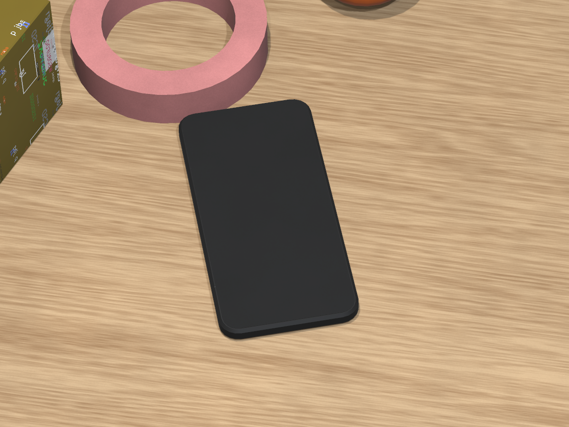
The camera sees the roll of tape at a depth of 5 feet.
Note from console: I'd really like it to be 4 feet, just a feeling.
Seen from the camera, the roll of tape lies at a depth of 5 feet.
